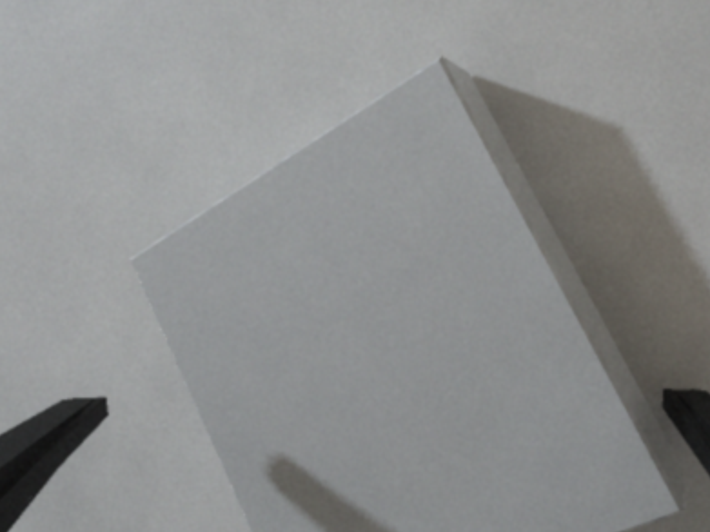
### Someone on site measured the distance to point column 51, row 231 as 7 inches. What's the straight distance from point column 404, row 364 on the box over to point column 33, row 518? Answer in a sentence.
It comes to 5 inches.

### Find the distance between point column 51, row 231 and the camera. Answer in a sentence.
That's 7 inches.

